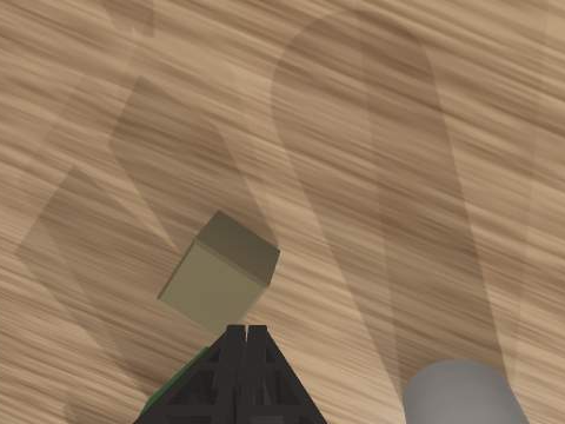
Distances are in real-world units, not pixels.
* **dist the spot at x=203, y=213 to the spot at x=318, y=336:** 0.083 m
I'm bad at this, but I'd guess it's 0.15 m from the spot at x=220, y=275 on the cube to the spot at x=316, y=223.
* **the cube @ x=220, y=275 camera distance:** 0.147 m
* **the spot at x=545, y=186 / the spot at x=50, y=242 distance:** 0.227 m
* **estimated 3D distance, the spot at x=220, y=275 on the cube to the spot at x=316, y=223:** 0.049 m
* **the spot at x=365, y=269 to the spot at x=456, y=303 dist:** 0.044 m
